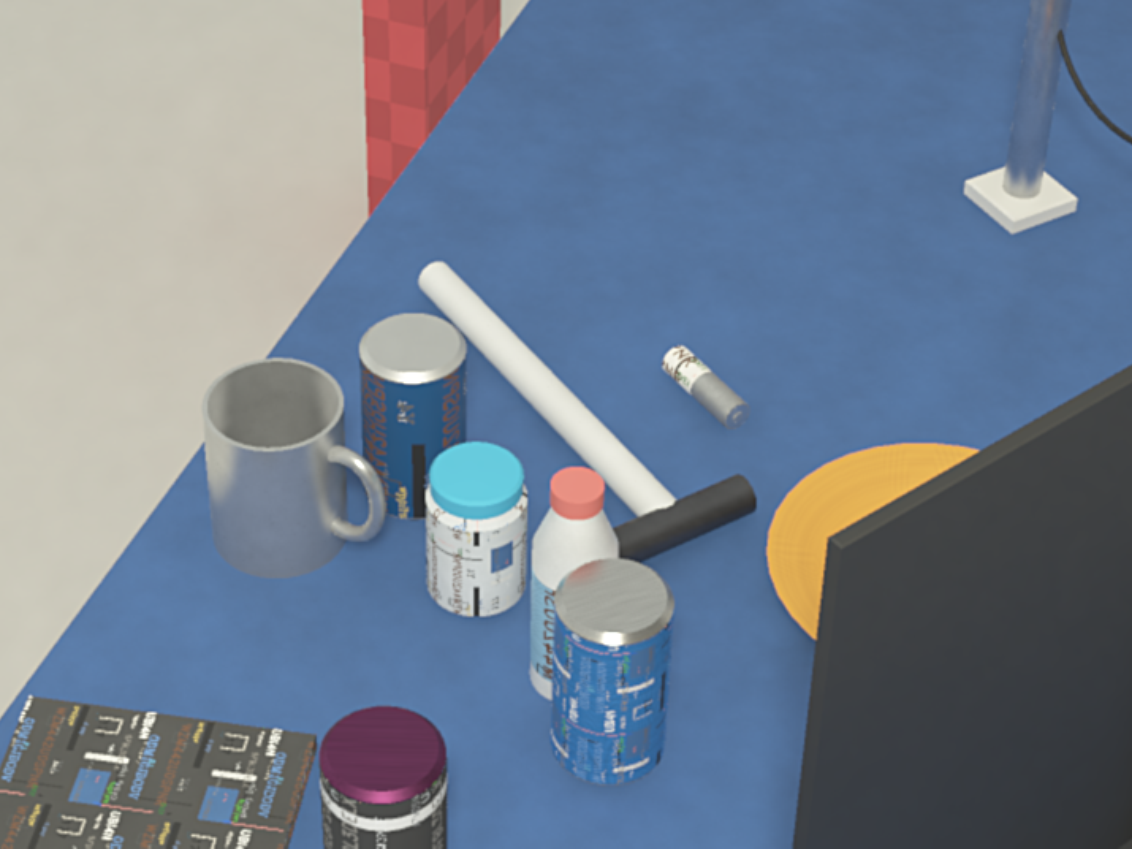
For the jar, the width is 0.06 metres.
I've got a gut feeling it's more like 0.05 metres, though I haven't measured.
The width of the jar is 0.06 metres.
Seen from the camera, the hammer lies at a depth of 1.68 metres.
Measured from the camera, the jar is 1.54 metres away.
